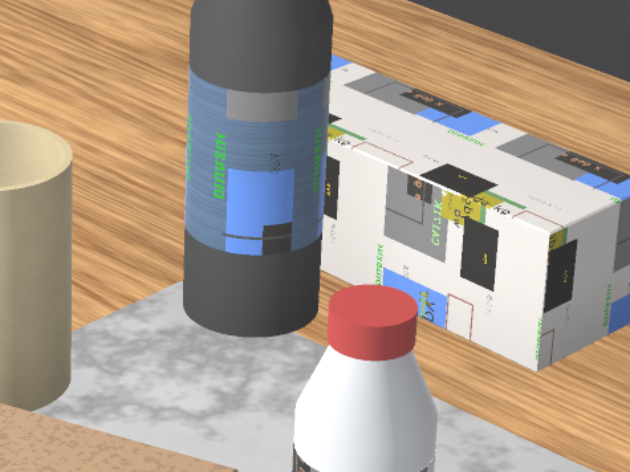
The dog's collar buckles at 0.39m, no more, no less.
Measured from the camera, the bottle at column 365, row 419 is 0.88m away.
